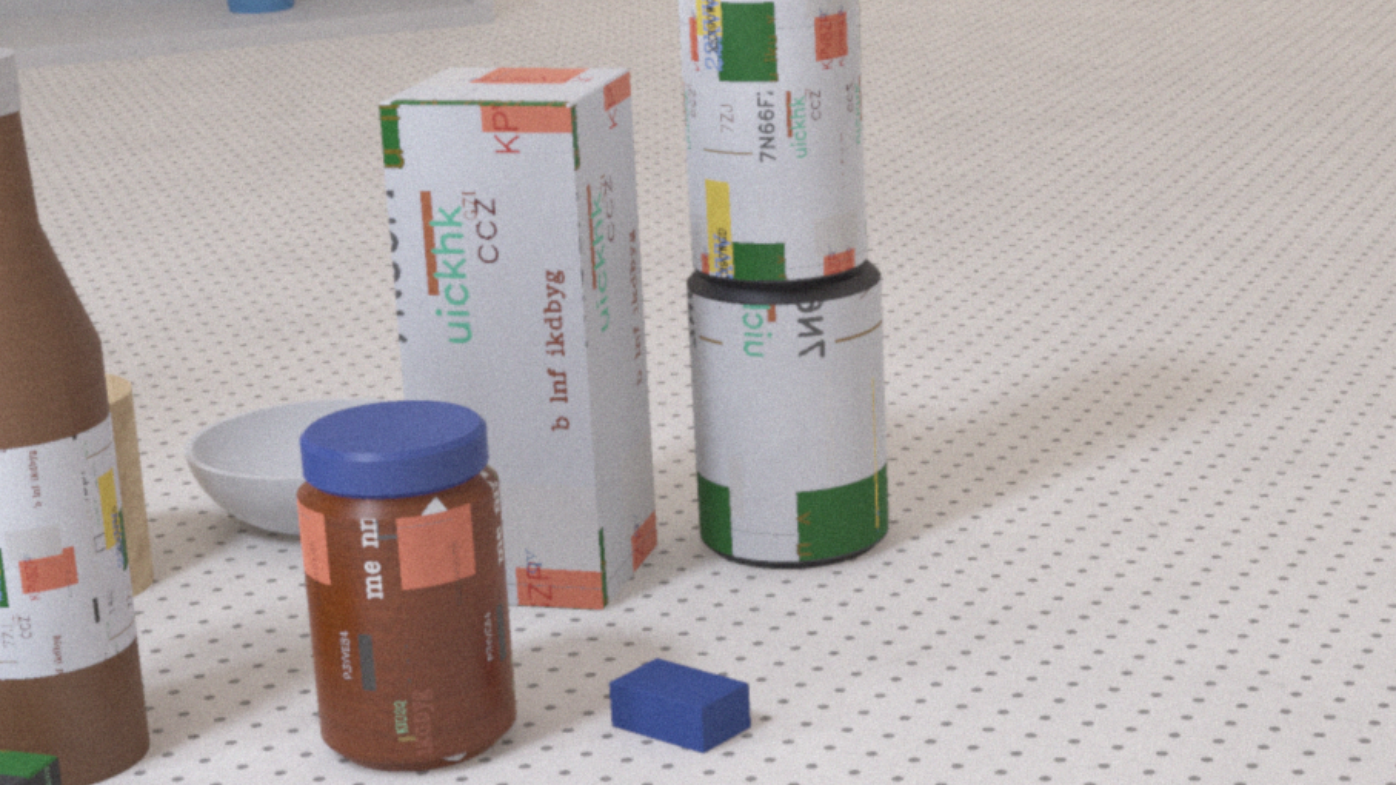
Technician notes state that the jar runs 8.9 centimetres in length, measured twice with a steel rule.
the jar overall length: 8.9 centimetres
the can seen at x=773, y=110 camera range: 72.7 centimetres
